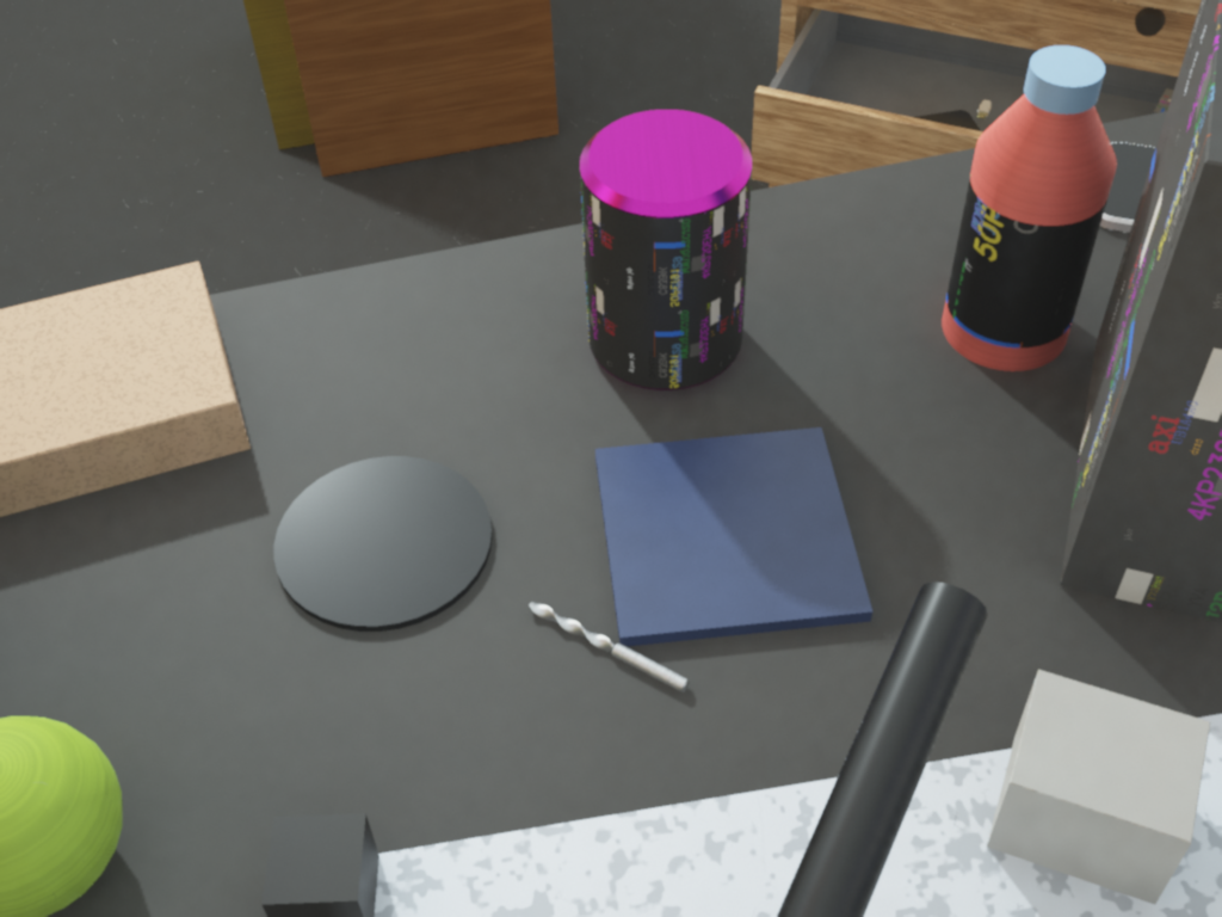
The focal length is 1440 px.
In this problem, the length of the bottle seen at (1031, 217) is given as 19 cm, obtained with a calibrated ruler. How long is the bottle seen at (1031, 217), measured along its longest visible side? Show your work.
True size ~ 19.0 cm, as given
There's nothing to calculate: the length is 19.0 cm.
